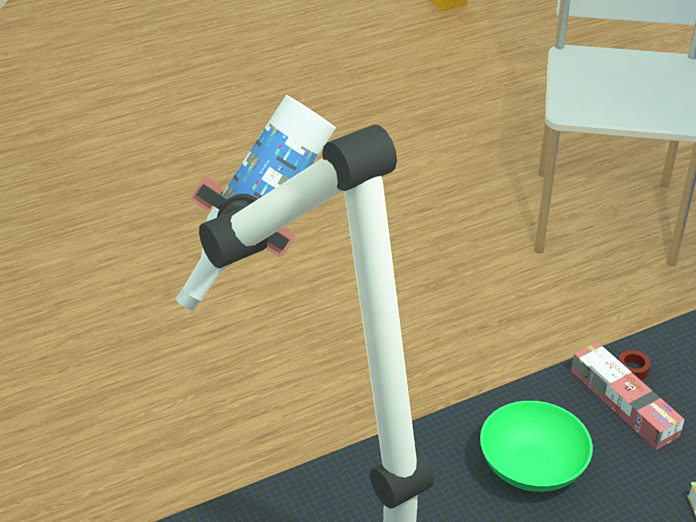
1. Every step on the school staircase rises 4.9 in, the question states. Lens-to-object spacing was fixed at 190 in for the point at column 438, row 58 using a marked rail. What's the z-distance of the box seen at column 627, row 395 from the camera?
About 76.3 in.
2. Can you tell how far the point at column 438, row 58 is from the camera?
190 in.
